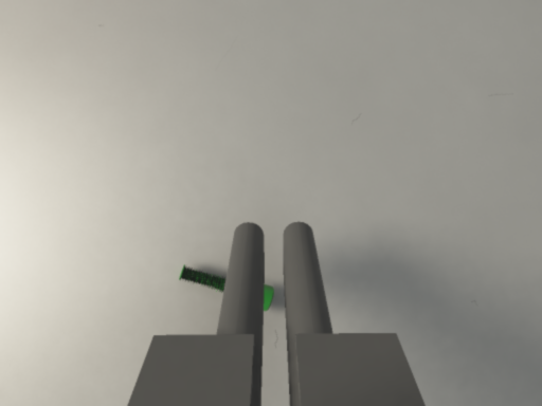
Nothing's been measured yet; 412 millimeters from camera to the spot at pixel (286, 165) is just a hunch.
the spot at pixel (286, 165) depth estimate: 145 millimeters.
